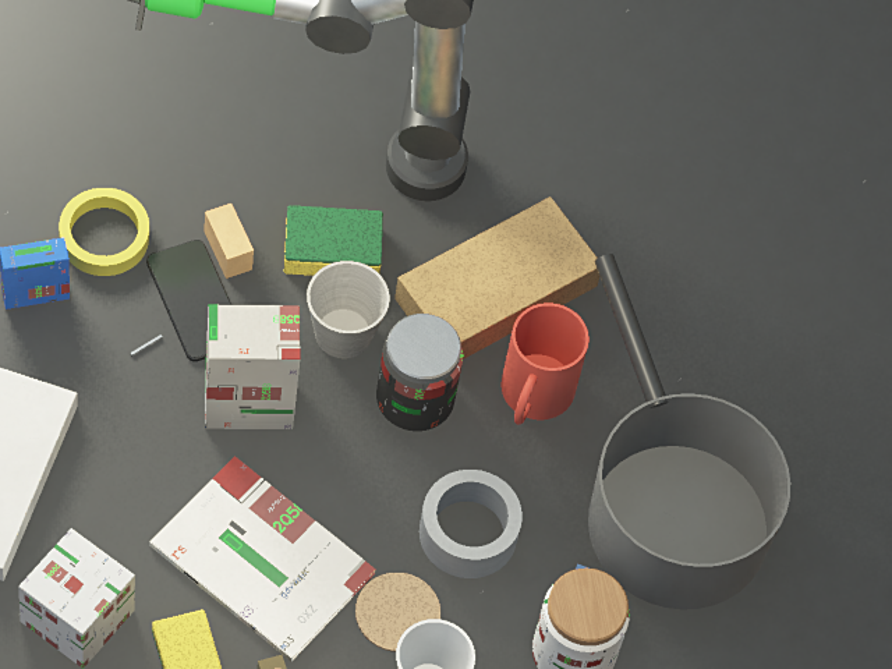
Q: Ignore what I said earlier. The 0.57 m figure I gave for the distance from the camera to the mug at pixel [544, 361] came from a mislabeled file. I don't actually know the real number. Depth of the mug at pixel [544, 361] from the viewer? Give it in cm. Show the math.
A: Physical size ≈ 13.1 cm
Edges: (532, 419), (557, 304)
Apparent size = √((557 − 532)² + (419 − 304)²) = 118 px
Focal length ≈ 3350 px
Depth = focal length × physical size ÷ apparent size = 3350 × 13.1 ÷ 118 = 371.9 cm
